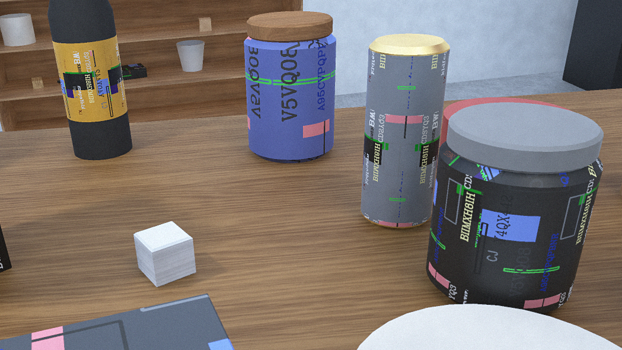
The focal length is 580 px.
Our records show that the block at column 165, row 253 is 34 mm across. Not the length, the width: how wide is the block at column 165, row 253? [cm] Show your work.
Real size = 3.4 cm (given)
No estimate is needed, so the answer is 3.4 cm.
